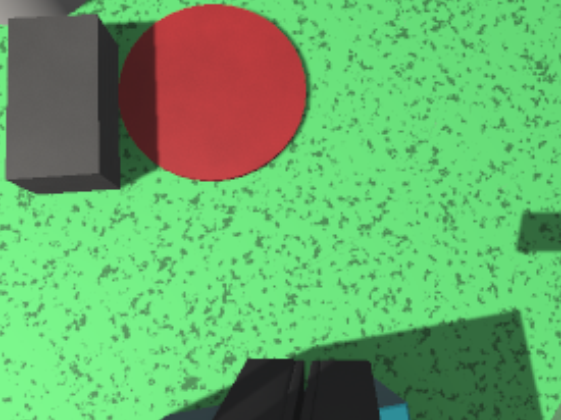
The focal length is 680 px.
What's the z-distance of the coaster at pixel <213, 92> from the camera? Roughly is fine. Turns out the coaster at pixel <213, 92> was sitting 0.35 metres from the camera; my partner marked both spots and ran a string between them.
0.35 metres
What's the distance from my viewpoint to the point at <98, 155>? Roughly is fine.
0.31 metres
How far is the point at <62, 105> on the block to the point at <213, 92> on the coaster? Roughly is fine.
0.07 metres
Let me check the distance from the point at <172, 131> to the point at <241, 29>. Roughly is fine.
0.06 metres
